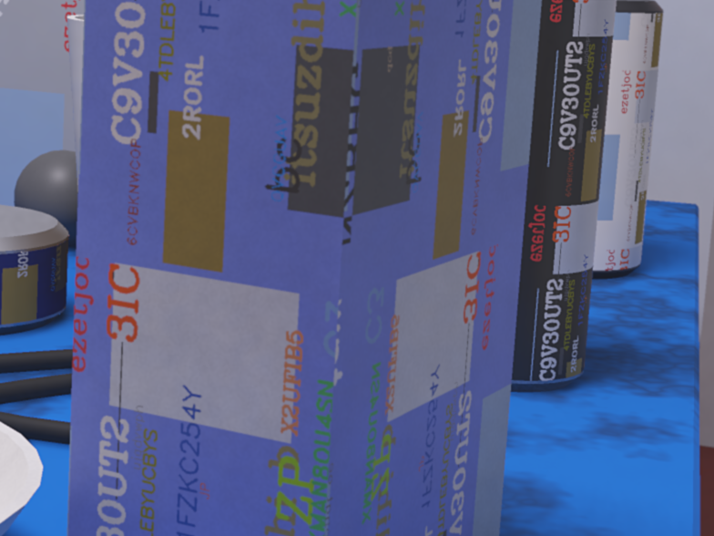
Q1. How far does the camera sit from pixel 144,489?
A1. That's 35.4 cm.

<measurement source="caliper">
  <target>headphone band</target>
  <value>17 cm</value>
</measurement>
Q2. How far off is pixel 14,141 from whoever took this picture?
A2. Estimated at 86.6 cm.

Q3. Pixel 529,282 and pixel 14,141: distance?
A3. About 37.2 cm, straight-line.

